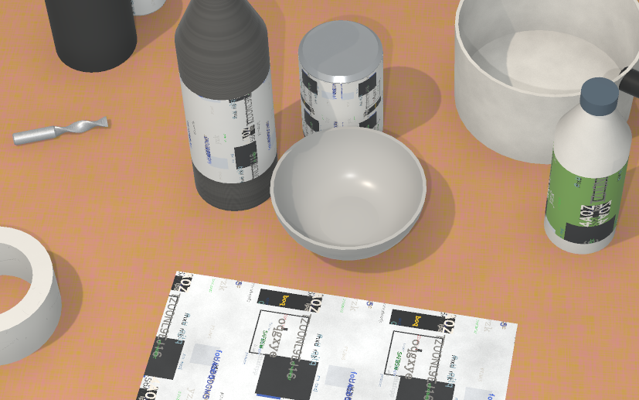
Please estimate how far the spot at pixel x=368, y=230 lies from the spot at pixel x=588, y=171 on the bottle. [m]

0.21 m.

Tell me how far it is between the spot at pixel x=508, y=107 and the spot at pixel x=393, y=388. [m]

0.27 m.

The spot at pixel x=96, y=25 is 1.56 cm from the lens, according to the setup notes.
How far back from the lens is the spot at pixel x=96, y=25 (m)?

That 1.56 cm doesn't fit this picture. I'd estimate 1.56 m.

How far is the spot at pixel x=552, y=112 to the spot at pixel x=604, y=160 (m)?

0.11 m.

